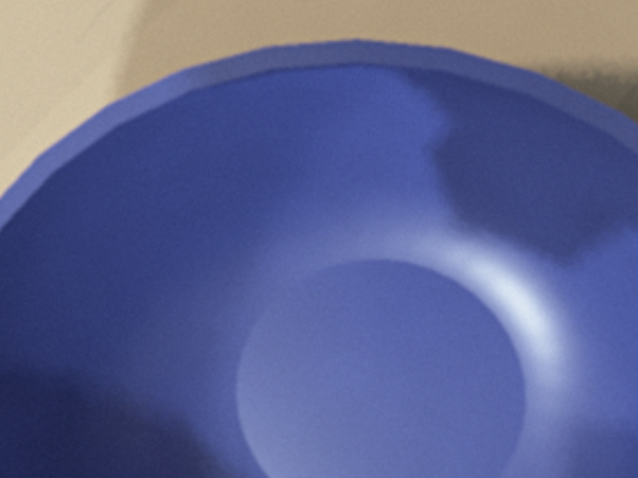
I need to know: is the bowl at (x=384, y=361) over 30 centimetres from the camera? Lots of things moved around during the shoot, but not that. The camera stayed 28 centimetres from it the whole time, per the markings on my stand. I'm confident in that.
no
